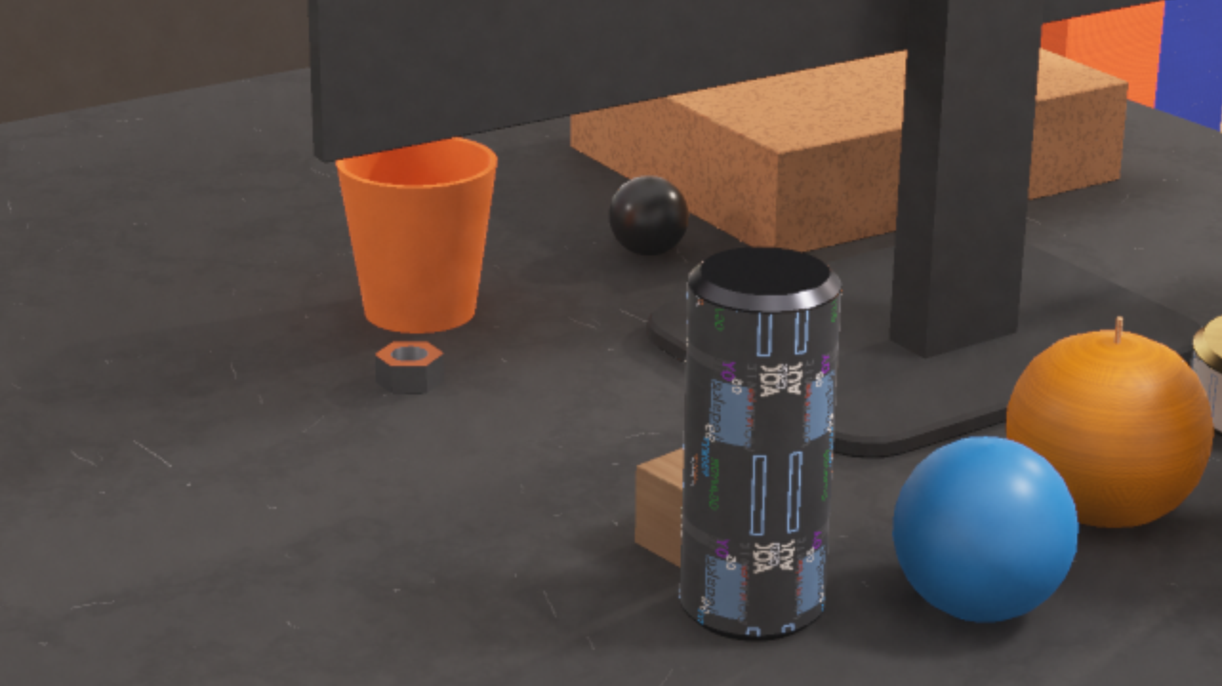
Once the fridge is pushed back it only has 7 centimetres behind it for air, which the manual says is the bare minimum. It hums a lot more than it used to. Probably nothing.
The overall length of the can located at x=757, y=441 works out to 14 centimetres.
